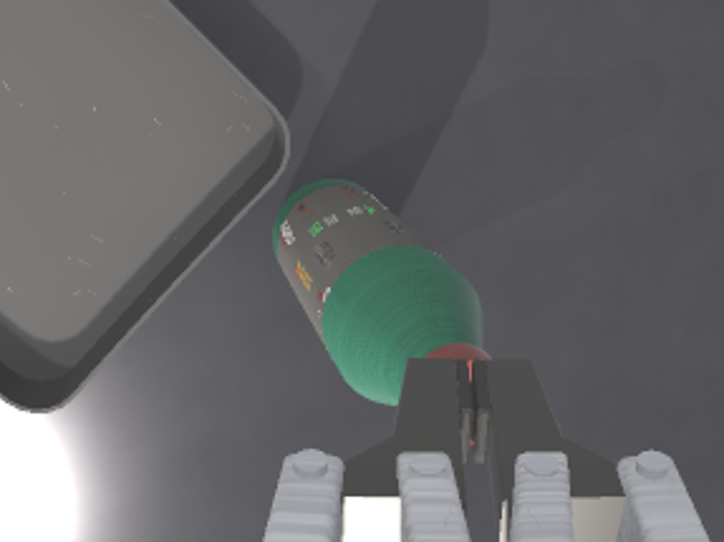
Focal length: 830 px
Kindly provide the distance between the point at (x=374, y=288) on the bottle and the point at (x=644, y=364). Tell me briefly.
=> Approximately 27.7 cm.
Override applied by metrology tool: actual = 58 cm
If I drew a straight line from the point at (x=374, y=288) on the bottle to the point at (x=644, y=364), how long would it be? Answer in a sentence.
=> I get 58 cm.
